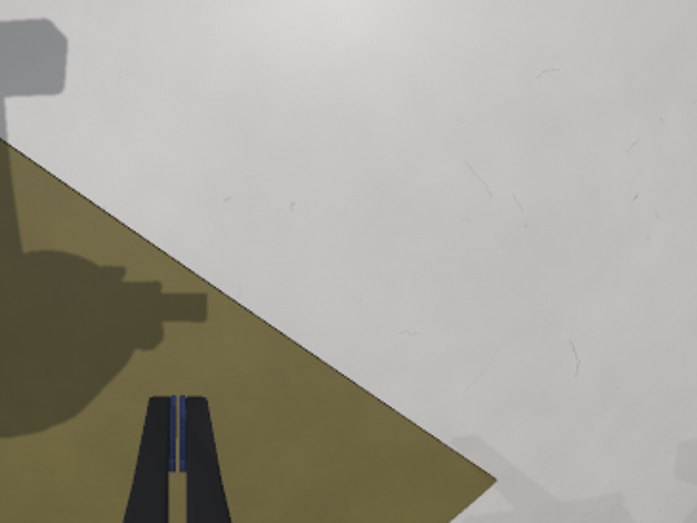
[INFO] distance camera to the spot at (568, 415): 37 cm.
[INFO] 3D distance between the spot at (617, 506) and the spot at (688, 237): 21 cm.
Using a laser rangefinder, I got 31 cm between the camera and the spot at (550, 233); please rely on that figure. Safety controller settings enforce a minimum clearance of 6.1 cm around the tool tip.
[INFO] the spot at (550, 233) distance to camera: 31 cm.
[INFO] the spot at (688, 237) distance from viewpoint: 33 cm.
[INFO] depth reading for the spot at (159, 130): 25 cm.
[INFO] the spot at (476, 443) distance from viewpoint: 35 cm.
